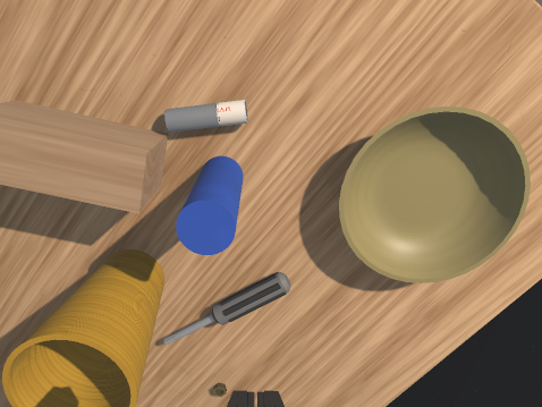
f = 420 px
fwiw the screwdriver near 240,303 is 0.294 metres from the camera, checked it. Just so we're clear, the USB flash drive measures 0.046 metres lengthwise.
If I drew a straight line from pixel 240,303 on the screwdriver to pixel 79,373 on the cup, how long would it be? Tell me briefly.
Straight line: 0.11 metres.
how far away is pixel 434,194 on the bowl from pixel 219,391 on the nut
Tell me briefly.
I get 0.224 metres.
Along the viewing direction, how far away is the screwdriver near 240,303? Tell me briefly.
Based on your figure, 0.294 metres.
